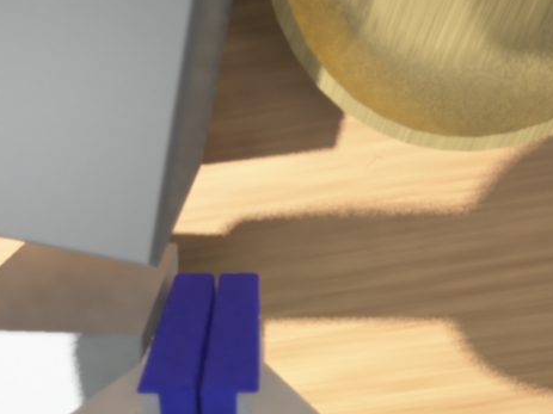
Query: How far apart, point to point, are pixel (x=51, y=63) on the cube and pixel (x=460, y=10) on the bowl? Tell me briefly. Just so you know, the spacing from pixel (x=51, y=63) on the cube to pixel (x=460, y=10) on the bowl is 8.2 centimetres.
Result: Based on your figure, 8.2 centimetres.
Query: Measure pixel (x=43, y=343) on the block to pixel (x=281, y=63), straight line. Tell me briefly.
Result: I get 7.4 centimetres.
